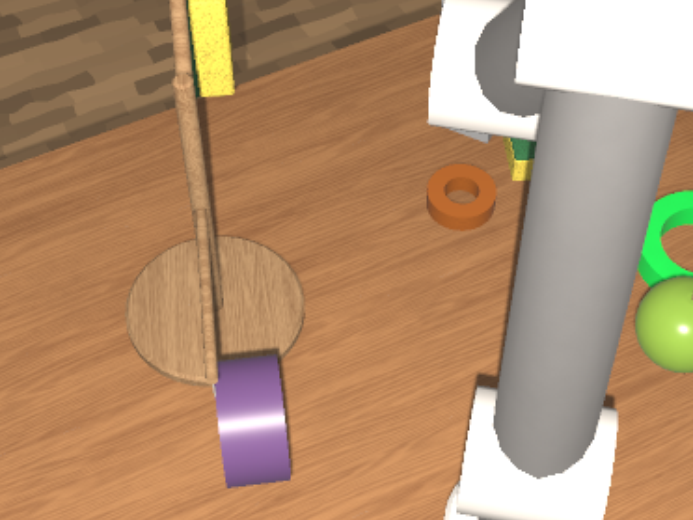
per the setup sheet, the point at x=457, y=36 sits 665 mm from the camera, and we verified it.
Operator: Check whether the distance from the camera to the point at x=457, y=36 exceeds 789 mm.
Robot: nope
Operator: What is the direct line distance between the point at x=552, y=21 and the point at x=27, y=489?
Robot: ~486 mm
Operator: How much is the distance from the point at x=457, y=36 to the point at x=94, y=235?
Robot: ~374 mm
